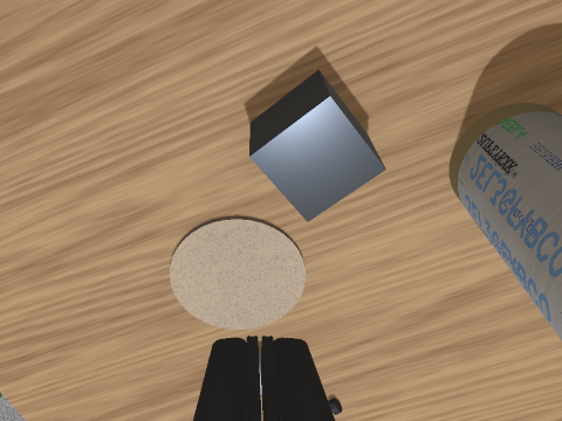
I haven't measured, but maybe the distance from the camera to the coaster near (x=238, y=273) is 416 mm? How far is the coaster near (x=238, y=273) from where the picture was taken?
The camera is 332 mm from the coaster near (x=238, y=273).
